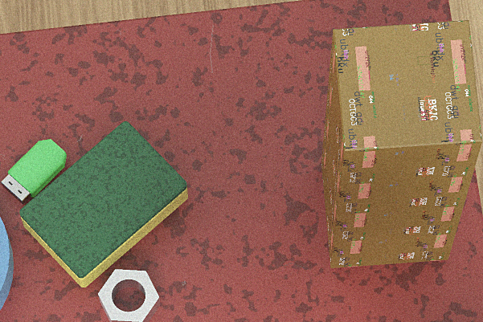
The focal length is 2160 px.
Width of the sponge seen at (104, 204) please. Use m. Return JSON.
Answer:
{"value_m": 0.06}
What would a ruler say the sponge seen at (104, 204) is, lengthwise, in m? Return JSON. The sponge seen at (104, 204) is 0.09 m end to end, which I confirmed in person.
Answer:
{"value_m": 0.09}
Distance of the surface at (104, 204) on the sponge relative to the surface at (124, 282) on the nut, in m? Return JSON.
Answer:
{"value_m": 0.05}
